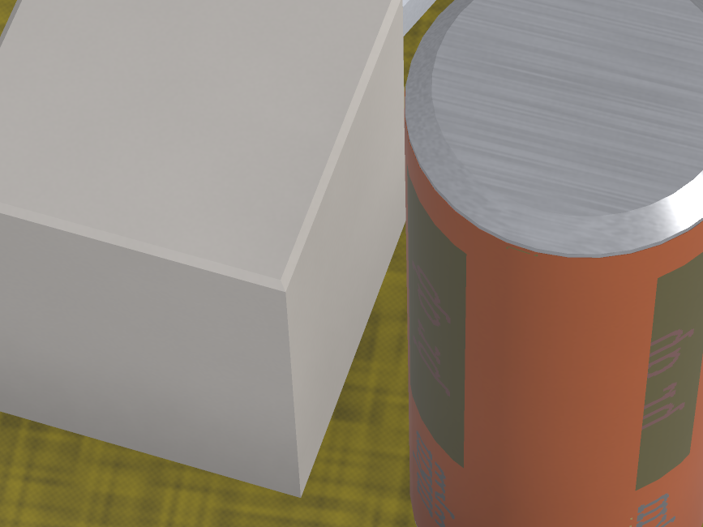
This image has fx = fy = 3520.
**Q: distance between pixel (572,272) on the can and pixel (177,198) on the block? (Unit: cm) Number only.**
9

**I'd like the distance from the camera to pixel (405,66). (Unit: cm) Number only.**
68.3

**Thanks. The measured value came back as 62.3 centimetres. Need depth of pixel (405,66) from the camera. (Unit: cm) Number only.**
62.3

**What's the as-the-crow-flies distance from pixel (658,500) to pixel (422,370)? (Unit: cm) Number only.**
4.4

